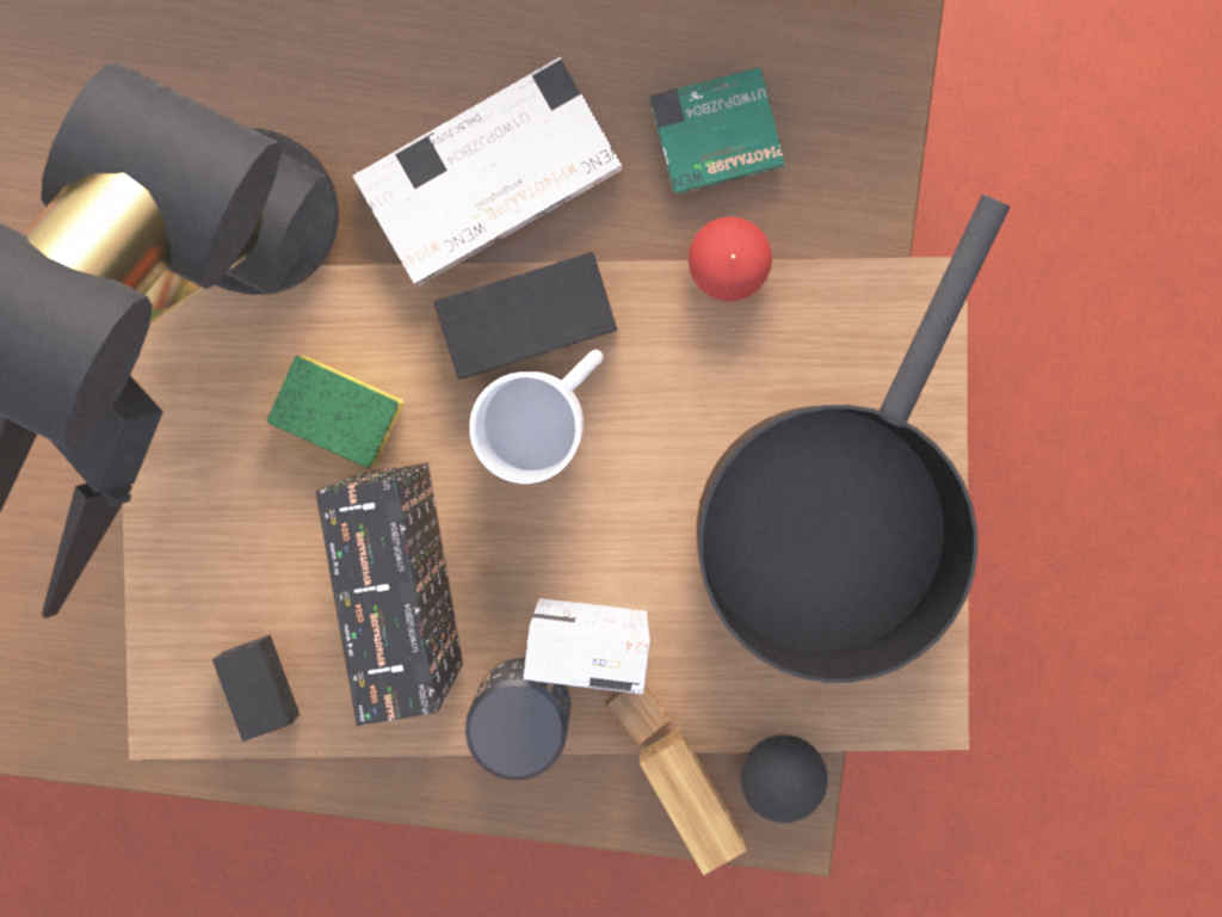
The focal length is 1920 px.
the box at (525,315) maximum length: 0.12 m.
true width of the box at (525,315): 0.06 m.
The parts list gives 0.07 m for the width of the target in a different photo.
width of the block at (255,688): 0.05 m.
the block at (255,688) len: 0.07 m.
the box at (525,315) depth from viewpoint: 1.43 m.
